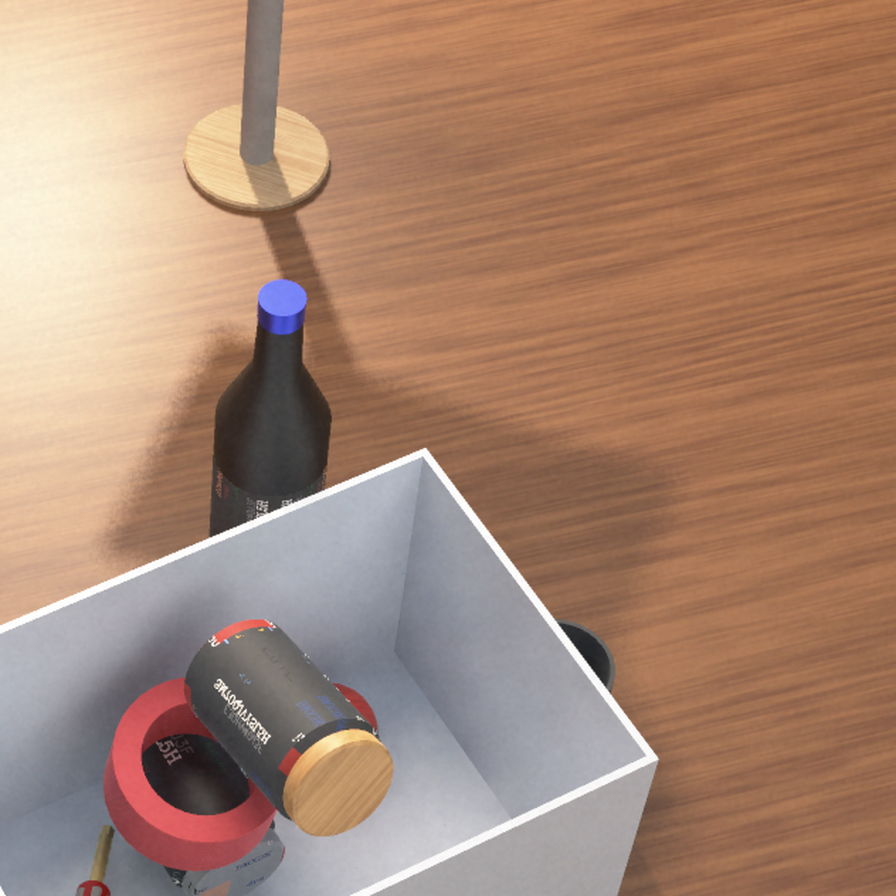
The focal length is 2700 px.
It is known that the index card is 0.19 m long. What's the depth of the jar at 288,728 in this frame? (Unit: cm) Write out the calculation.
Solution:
Physical size ≈ 14.5 cm
Opposite edges: (208, 640), (368, 816)
Apparent size = √((368 - 208)² + (816 - 640)²) = 238 px
Depth = focal length · physical size / apparent size = 2700 · 14.5 / 238 = 164.5 cm
